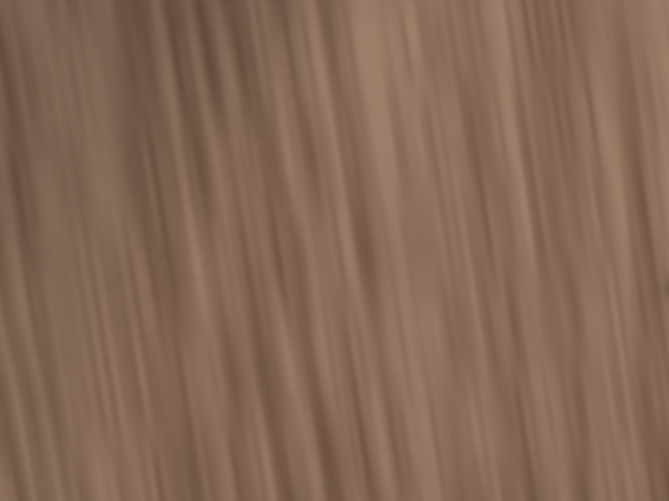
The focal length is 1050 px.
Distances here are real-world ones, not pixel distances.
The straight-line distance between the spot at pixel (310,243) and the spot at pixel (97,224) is 0.047 m.
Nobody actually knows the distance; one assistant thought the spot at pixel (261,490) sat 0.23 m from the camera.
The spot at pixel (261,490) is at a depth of 0.249 m.
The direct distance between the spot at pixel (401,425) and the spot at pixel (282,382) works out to 0.03 m.
